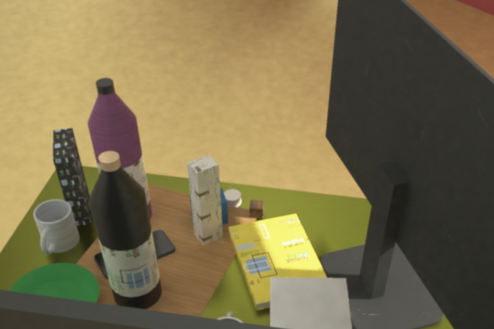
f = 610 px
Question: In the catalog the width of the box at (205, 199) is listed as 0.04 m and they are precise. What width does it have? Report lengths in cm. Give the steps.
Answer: True span = 4.0 cm (as stated)
Answer: 4.0 cm
